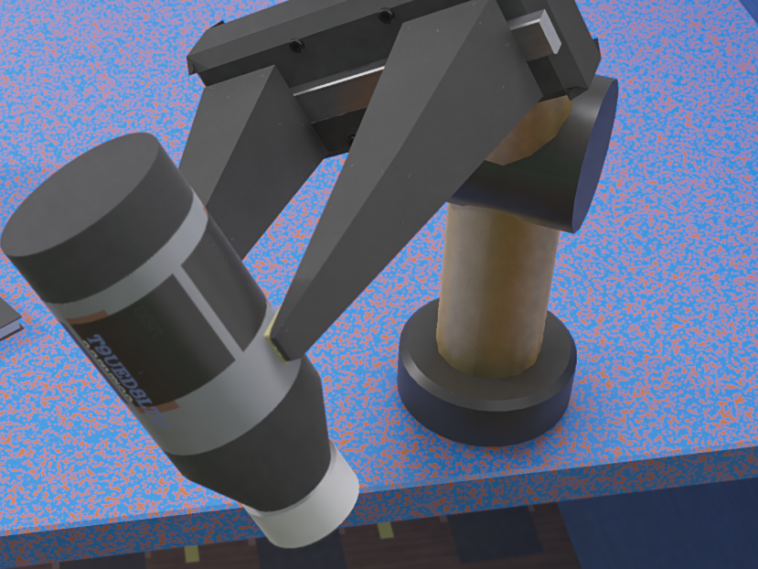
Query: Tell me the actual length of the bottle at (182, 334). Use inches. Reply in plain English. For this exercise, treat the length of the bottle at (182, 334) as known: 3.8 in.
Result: Along its longest axis, the bottle at (182, 334) measures 3.8 in.
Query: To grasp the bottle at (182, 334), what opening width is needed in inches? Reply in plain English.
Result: In reality, the bottle at (182, 334) is 1.4 in wide.
